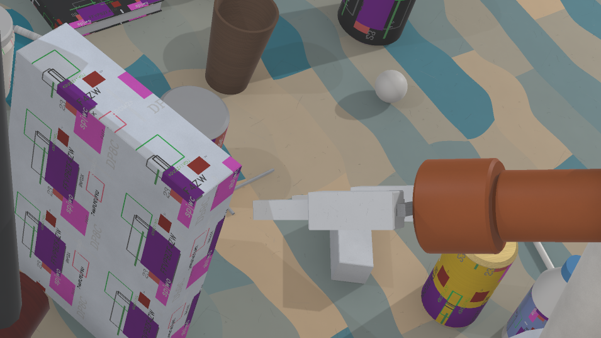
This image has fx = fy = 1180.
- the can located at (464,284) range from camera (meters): 1.188
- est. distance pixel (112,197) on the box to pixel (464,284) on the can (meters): 0.386
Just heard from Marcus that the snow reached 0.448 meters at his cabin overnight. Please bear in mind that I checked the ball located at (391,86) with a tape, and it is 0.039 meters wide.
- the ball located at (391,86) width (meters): 0.039
